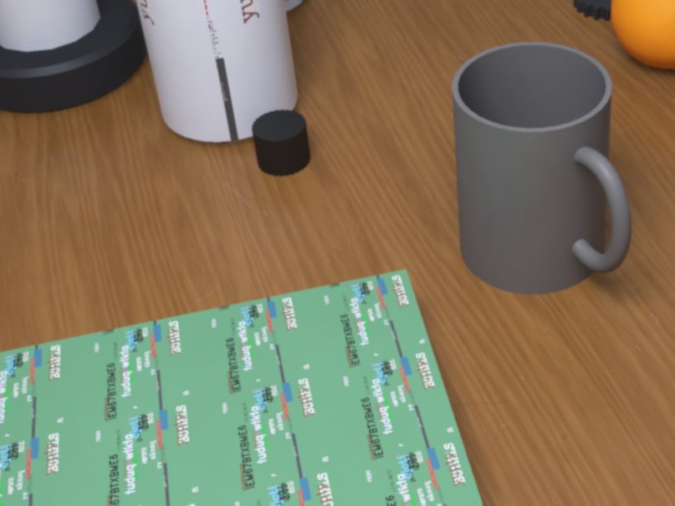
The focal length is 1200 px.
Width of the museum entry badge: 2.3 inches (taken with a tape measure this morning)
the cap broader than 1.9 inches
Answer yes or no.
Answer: No.
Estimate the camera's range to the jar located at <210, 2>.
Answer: About 27.4 inches.
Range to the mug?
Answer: About 23.5 inches.
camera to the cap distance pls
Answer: About 28.3 inches.
